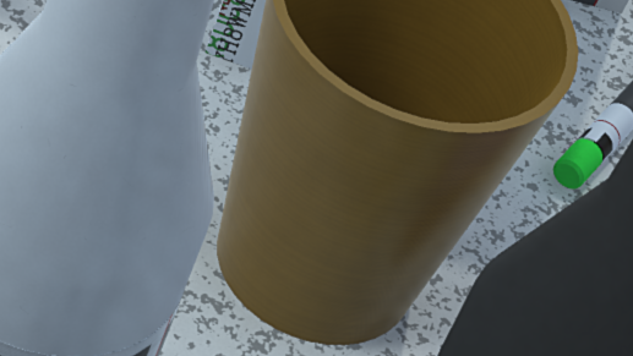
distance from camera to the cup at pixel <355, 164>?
approximately 66.8 cm
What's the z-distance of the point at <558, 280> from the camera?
approximately 53.8 cm
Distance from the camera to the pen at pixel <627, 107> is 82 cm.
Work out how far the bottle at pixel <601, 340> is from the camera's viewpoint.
approximately 53.6 cm
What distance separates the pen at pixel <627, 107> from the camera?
82 cm
